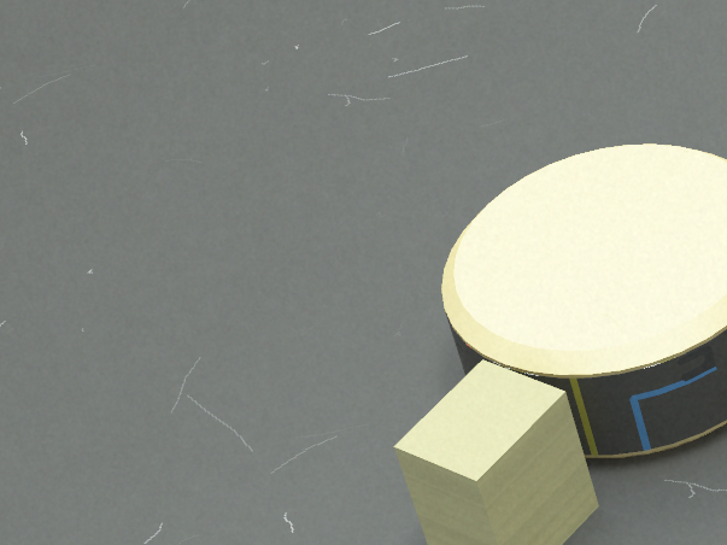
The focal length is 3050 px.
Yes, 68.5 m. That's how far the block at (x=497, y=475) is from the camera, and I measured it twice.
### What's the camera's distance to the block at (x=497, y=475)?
Roughly 68.5 centimeters. The 68.5 m figure must have the wrong number or unit.

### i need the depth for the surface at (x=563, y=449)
70.1 centimeters

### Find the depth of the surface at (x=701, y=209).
73.7 centimeters

